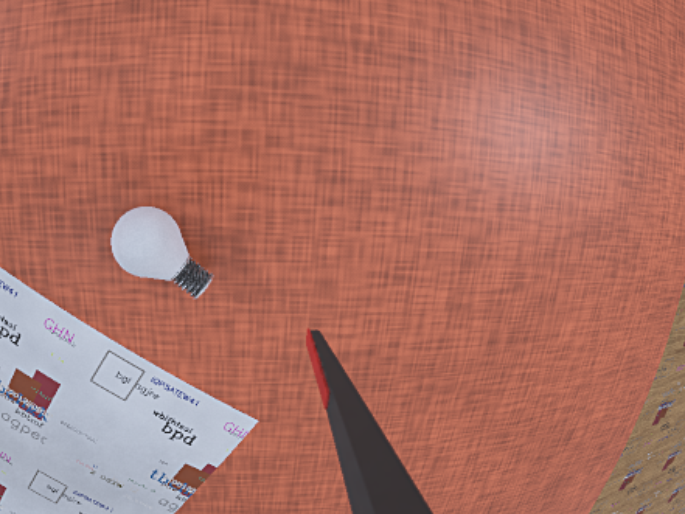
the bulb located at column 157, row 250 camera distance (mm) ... 162
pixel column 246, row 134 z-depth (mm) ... 185
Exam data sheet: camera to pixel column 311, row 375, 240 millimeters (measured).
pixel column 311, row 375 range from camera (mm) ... 240
